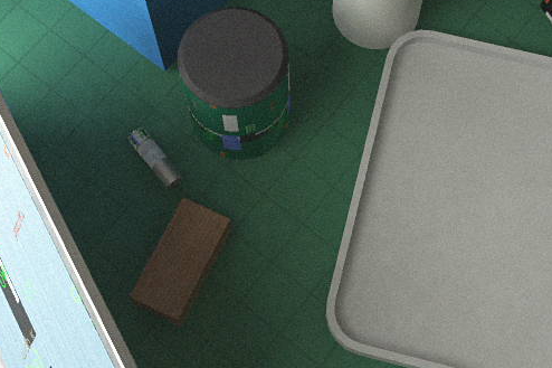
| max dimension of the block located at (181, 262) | 80 mm. |
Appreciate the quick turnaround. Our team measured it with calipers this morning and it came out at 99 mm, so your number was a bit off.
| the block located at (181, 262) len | 99 mm. |
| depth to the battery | 982 mm. |
